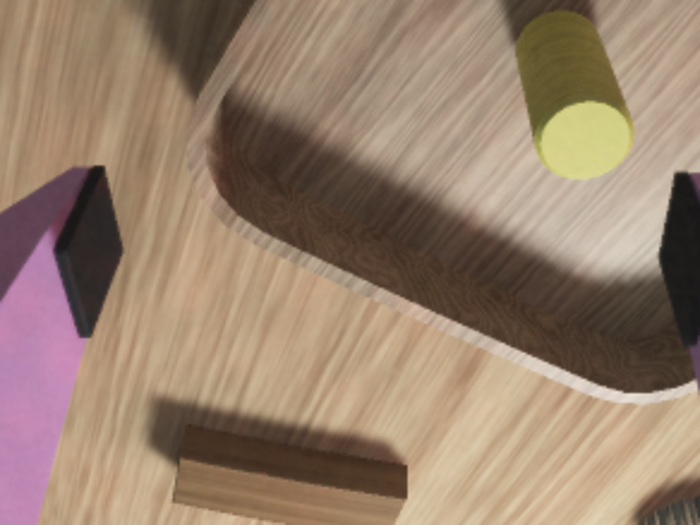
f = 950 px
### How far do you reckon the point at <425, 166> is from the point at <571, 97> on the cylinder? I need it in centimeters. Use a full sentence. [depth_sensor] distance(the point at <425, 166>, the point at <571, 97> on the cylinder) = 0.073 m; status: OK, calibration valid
In the real scene, the point at <571, 97> on the cylinder and the point at <425, 166> are separated by 7.3cm, point to point.

